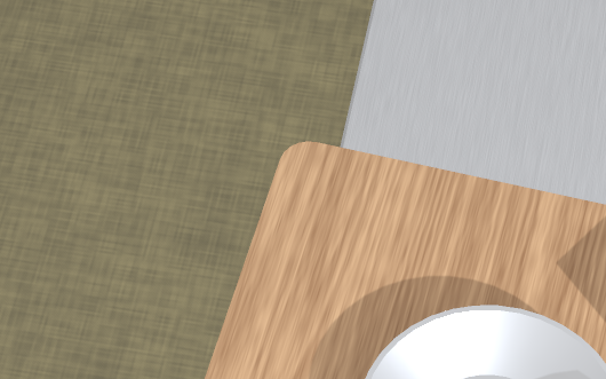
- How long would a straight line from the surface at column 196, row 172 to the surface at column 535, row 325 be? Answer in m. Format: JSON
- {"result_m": 1.1}
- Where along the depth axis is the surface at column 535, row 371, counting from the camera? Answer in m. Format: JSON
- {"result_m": 1.3}
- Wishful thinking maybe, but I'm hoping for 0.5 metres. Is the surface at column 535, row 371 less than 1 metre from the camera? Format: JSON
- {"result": false}
